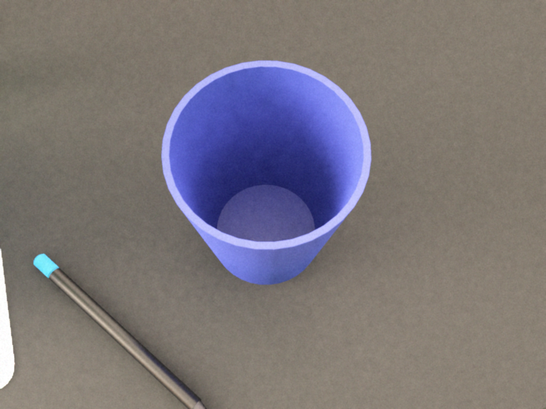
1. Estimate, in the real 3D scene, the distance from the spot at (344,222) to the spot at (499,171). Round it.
10cm.
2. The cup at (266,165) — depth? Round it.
35cm.
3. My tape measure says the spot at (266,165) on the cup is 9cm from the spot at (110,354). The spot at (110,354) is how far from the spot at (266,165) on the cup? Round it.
9cm.
